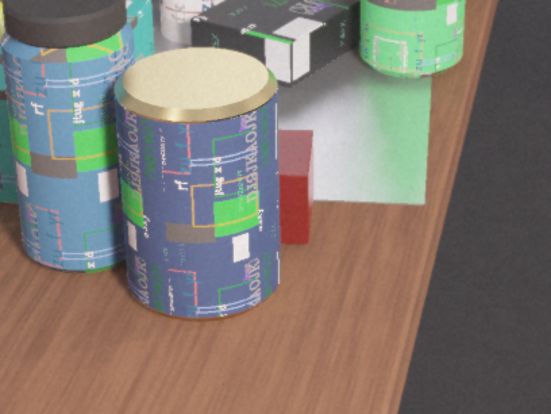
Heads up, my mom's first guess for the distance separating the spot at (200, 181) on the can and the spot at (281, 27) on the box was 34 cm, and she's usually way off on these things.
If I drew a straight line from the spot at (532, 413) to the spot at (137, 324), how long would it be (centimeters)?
134
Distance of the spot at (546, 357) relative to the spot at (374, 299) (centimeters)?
140
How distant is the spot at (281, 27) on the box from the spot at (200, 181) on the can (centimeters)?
29
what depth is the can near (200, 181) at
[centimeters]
67
